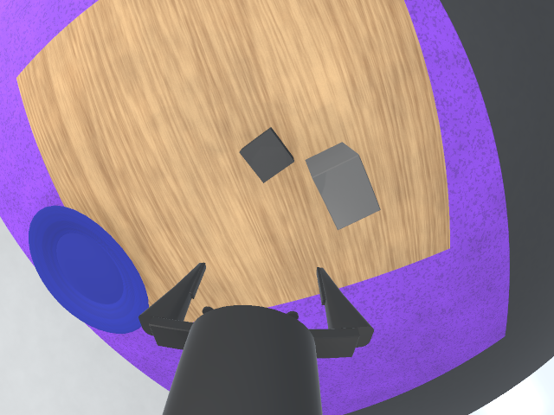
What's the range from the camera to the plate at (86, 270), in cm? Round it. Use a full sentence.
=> The distance between the lens and the plate at (86, 270) is 26 centimetres.
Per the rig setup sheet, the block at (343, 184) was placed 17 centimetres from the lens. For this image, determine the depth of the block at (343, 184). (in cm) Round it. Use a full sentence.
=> In camera coordinates, the block at (343, 184) has a depth of 17 centimetres.
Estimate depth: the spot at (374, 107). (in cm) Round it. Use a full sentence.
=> The spot at (374, 107) sits 20 centimetres from the camera.
